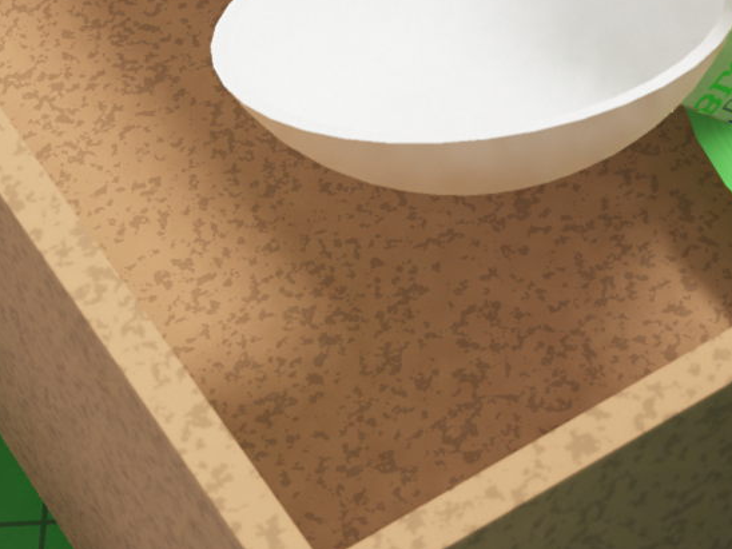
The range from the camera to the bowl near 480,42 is 64.9 centimeters.
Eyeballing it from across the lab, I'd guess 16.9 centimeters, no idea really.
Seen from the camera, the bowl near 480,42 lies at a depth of 64.9 centimeters.
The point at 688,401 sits 48.6 centimeters from the camera.
